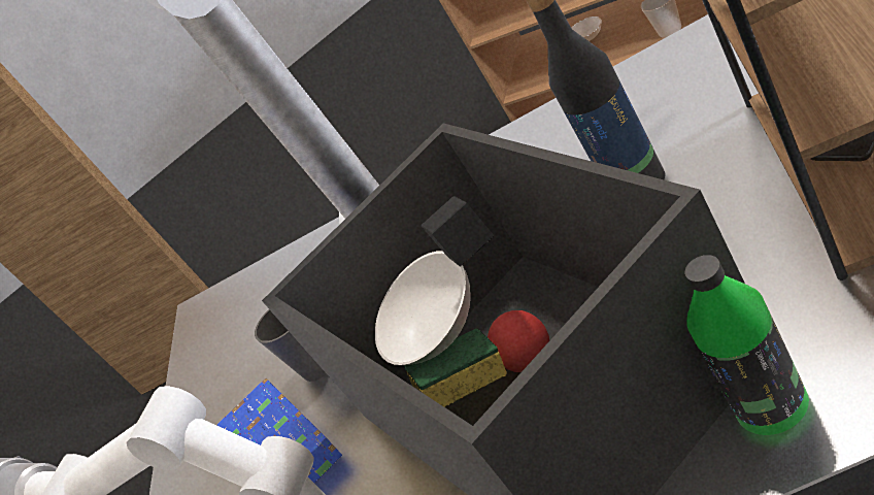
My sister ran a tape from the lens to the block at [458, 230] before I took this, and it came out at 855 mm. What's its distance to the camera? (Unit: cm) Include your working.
Depth = 85.5 cm, as given
Answer: 85.5 cm
